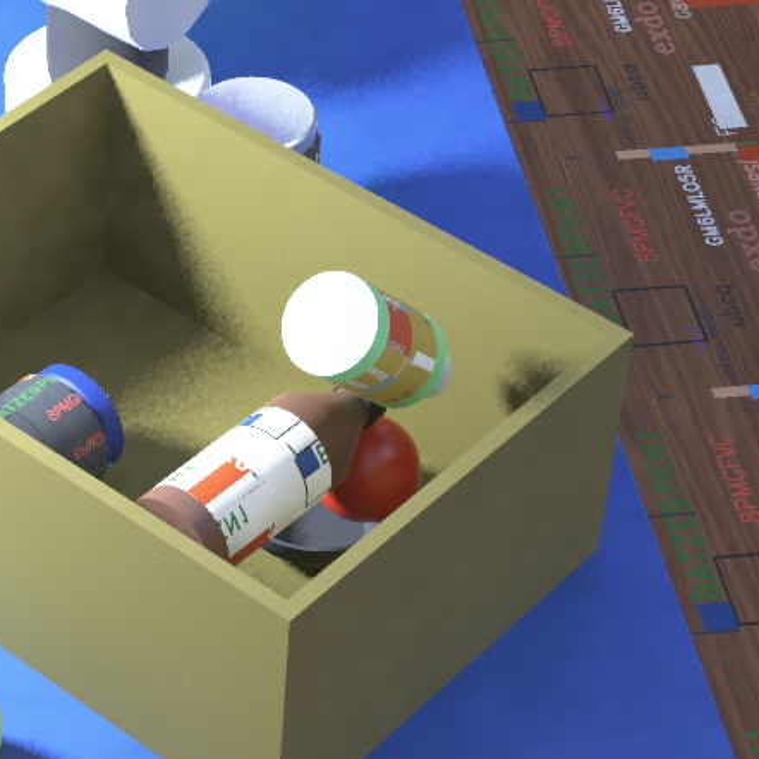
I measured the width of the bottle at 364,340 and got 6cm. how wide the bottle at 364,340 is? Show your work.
Real size = 6.0 cm (as stated)
There's nothing to calculate: the width is 6.0 cm.
